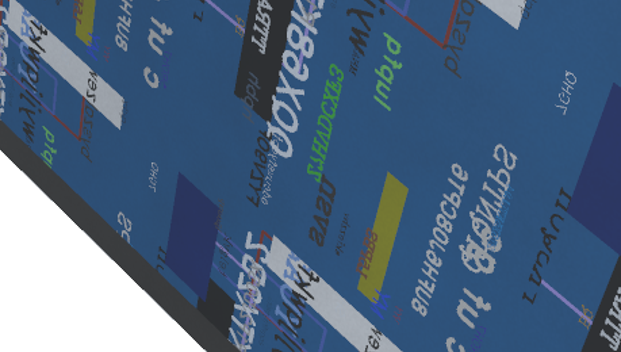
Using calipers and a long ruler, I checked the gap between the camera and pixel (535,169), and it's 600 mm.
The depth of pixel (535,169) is 600 mm.
